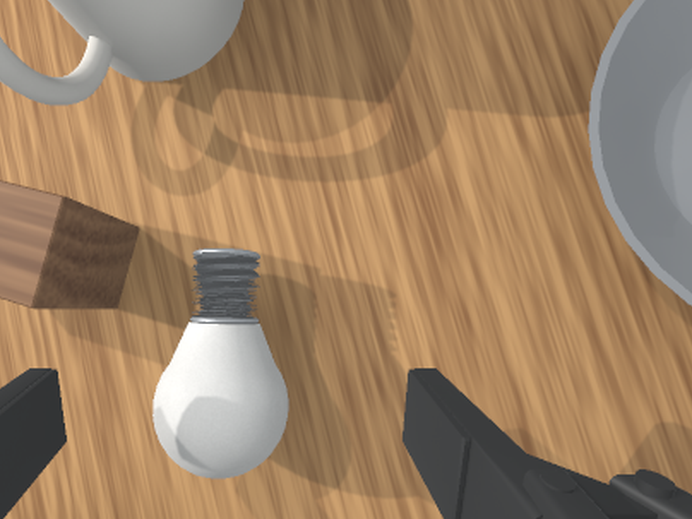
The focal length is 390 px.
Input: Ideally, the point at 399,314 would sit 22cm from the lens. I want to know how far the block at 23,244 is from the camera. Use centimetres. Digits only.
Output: 11.1
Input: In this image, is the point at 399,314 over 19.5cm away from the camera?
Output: no
